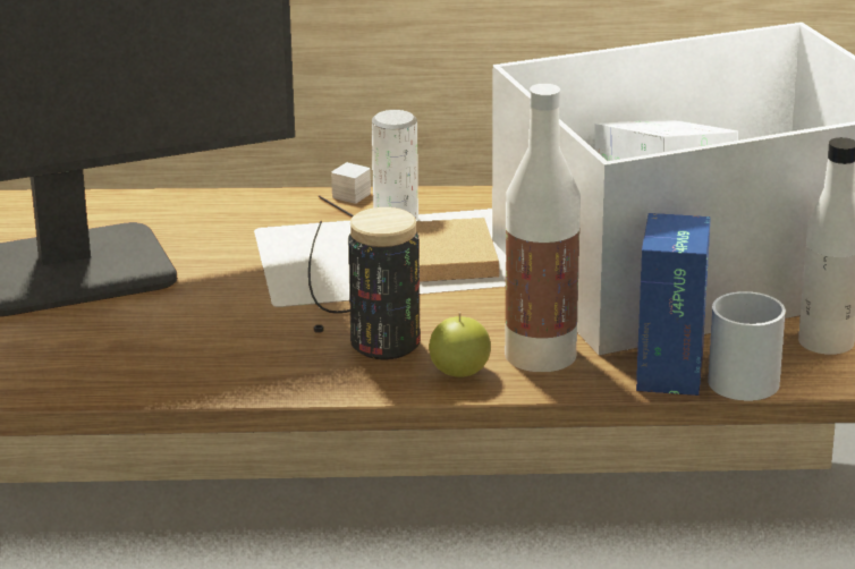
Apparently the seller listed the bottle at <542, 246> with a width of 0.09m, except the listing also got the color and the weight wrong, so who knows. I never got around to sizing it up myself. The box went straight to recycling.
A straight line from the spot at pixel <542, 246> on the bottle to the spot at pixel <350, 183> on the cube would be 0.49m long.
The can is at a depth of 2.4m.
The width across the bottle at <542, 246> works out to 0.07m.
